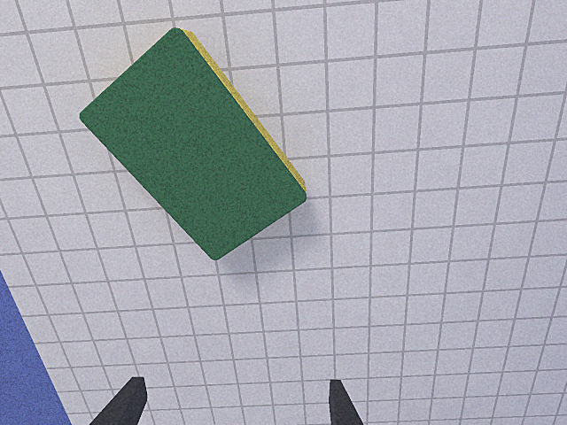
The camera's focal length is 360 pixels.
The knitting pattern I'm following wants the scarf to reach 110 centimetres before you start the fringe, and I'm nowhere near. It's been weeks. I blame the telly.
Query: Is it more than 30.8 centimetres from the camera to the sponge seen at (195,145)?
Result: No
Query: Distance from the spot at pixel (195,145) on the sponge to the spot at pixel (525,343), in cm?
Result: 29 centimetres
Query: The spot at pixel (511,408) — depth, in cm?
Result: 31.3 centimetres
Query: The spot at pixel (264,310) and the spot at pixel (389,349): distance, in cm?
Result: 10.6 centimetres
